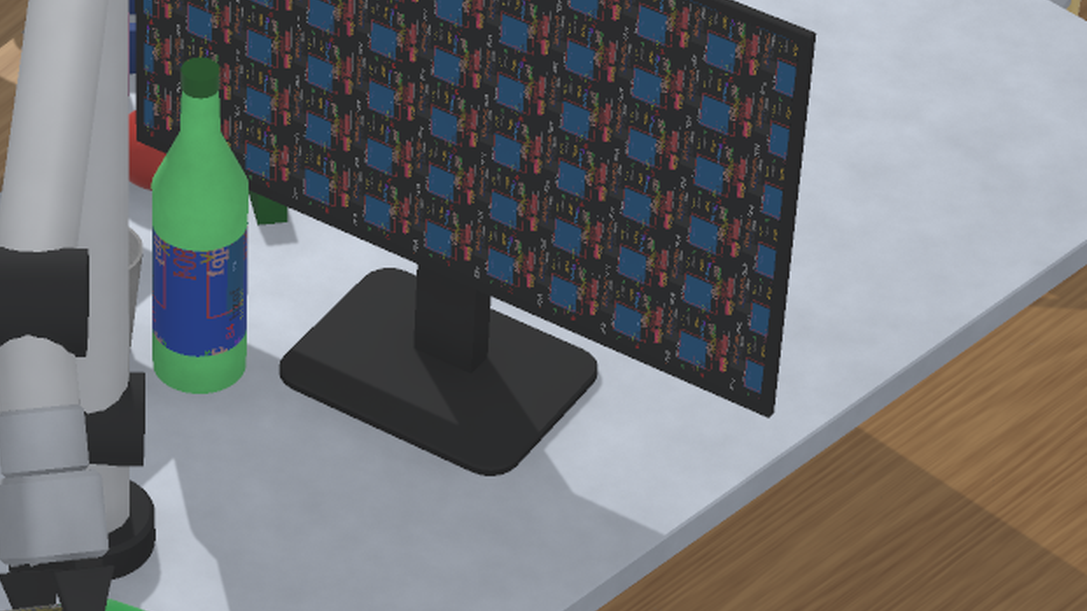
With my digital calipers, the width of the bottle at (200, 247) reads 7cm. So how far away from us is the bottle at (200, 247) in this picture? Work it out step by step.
Actual size ≈ 7.0 cm (as stated)
Edge pixels: (153, 225), (247, 225)
Size in the image = 247 - 153 = 94 px
Focal length ≈ 4390 px
Depth = focal length · actual size / size in the image = 4390 · 7.0 / 94 = 326.9 cm
